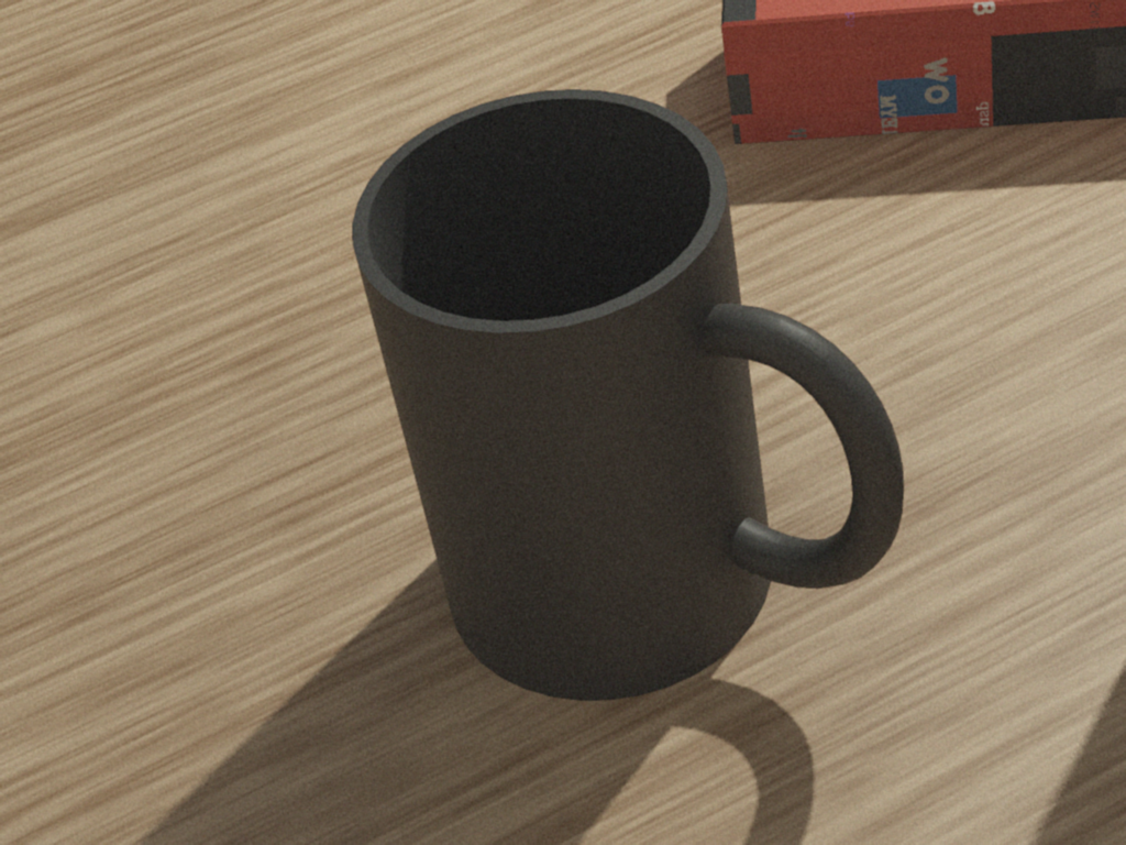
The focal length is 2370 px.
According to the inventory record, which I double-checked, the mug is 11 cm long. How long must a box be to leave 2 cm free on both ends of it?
15 cm
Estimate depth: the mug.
39 cm
